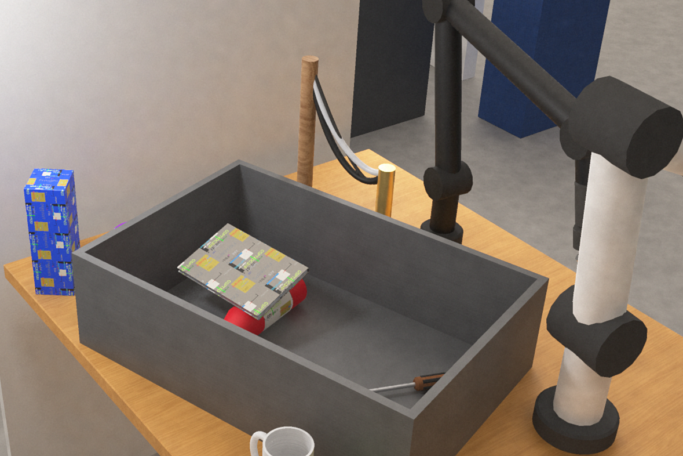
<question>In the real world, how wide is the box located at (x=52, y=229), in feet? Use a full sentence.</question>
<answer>The box located at (x=52, y=229) measures 0.3 feet across.</answer>
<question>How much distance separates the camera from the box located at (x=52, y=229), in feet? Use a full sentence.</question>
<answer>The box located at (x=52, y=229) is at a depth of 5.5 feet.</answer>
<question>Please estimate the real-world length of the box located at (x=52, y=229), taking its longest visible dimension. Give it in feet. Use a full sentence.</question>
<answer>The true length of the box located at (x=52, y=229), not its pixel size, is 0.7 feet.</answer>
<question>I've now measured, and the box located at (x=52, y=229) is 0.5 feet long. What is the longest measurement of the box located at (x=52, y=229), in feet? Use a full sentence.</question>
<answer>The longest visible dimension of the box located at (x=52, y=229) is 0.5 feet.</answer>
